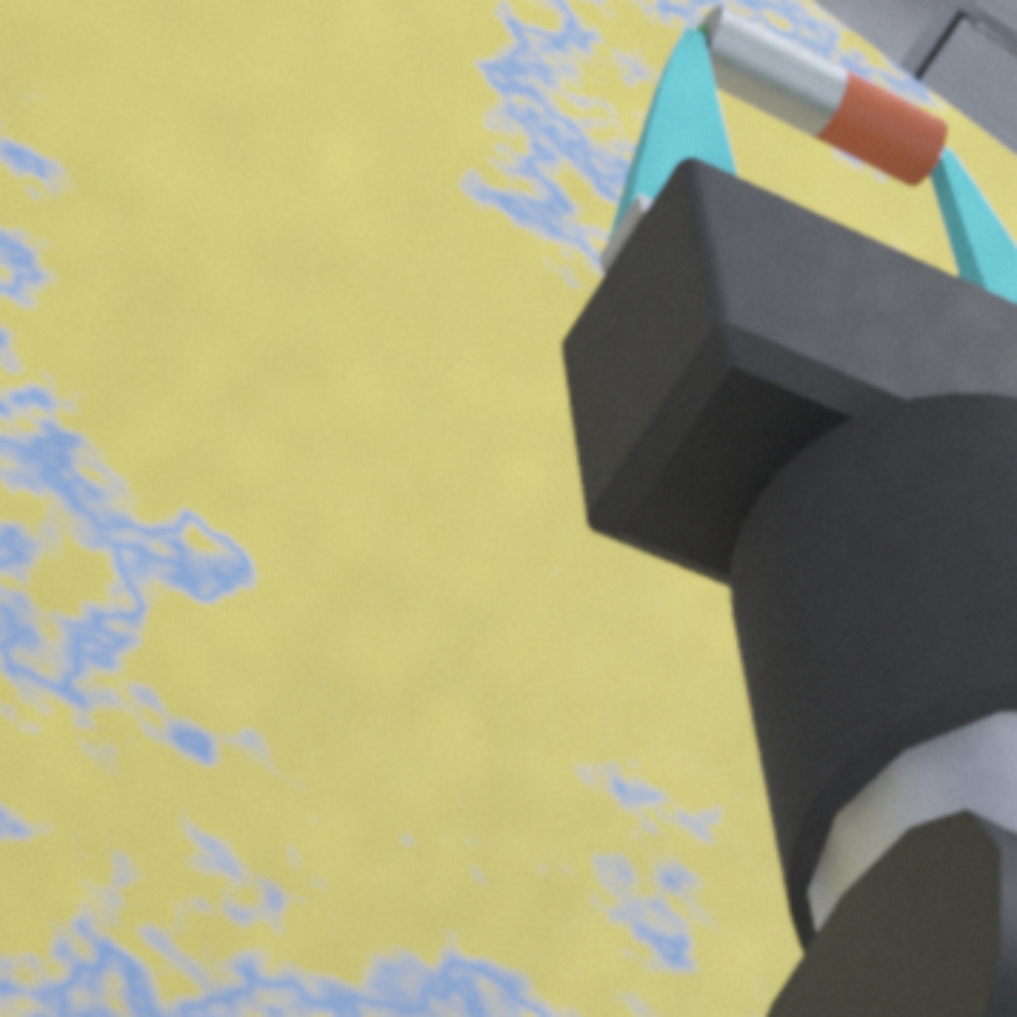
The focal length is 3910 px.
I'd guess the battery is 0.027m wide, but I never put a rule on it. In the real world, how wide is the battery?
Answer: about 0.014m
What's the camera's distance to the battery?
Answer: about 0.725m
